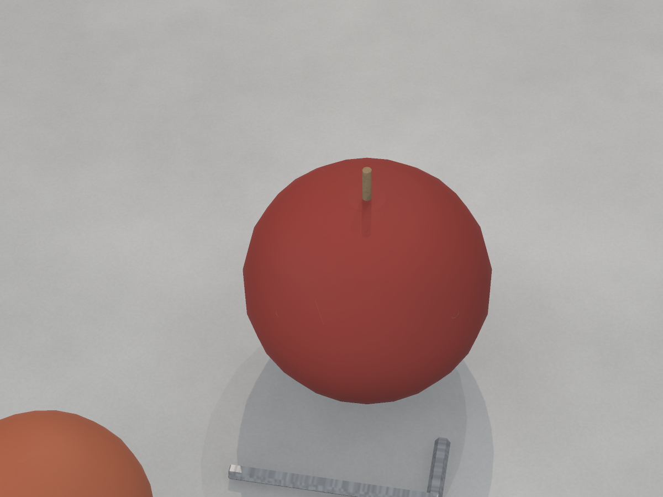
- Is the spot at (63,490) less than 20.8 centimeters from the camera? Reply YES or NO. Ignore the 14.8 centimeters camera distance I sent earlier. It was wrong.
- NO
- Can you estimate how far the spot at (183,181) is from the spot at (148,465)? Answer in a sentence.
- The straight-line distance between the spot at (148,465) and the spot at (183,181) is 11.8 centimeters.
